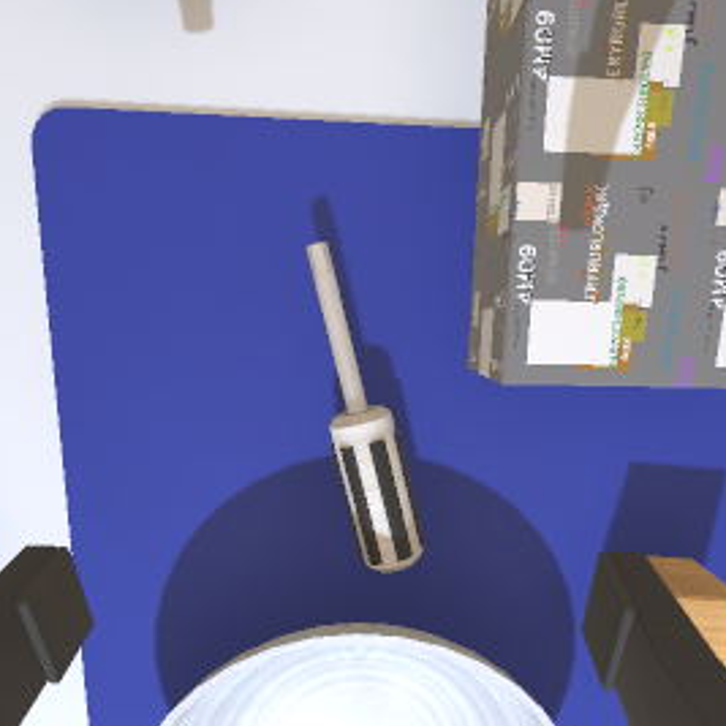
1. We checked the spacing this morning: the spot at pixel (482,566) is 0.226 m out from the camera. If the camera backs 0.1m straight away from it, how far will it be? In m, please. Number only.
0.326
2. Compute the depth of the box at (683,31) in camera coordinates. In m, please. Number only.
0.158
